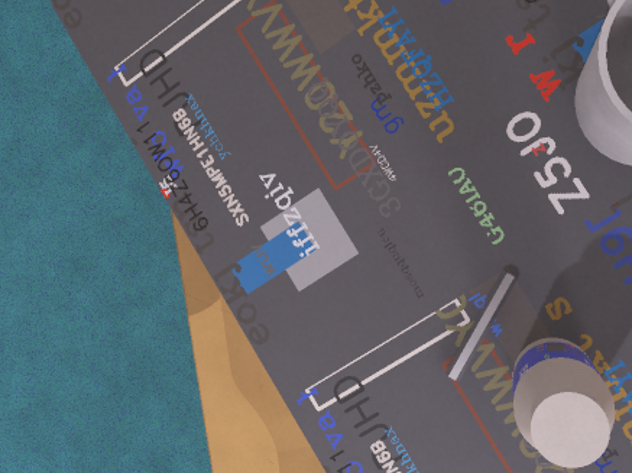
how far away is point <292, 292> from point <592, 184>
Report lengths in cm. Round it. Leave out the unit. 18
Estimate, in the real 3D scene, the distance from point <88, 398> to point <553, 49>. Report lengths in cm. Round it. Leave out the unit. 103
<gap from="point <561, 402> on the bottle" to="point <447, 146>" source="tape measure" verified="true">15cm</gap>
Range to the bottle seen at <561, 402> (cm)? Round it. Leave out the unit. 24
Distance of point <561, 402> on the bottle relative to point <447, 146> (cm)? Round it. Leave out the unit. 15
